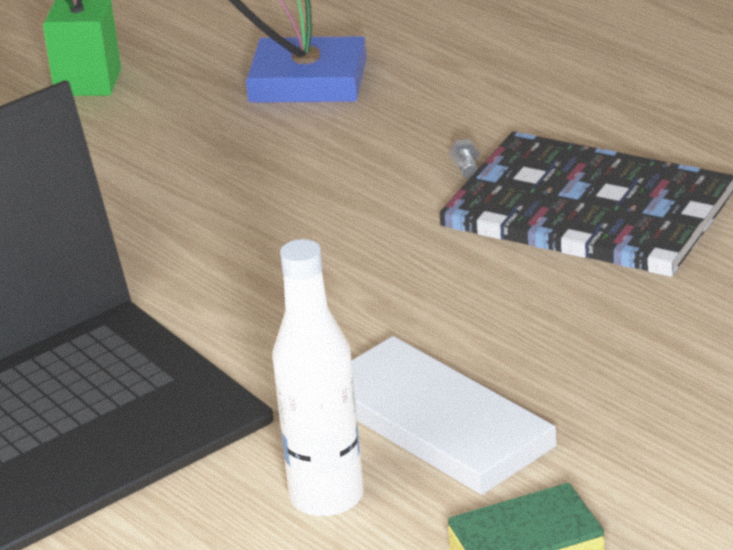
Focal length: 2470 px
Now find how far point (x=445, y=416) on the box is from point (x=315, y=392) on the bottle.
approximately 17 cm
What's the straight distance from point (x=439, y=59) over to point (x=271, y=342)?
approximately 52 cm
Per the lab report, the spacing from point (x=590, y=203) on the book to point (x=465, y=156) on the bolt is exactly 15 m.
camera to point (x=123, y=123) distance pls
approximately 250 cm
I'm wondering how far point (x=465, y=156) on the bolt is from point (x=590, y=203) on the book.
About 15 cm, going by the photo. Is 15 m a typo?
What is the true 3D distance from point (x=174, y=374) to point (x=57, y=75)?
approximately 55 cm
